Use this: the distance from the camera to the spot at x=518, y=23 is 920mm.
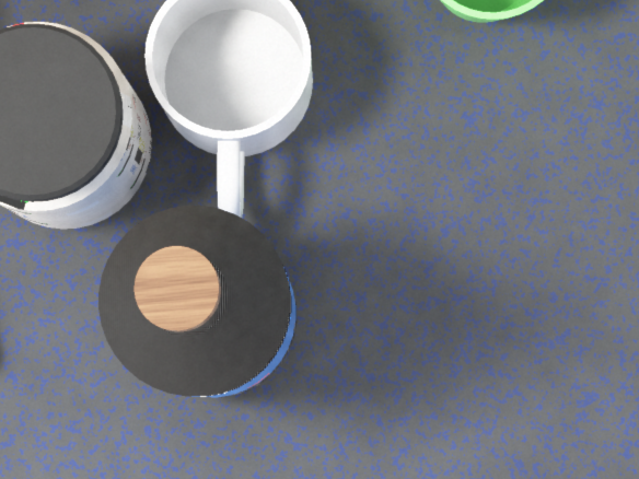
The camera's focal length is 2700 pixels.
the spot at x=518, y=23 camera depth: 920mm
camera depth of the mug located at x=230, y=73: 917mm
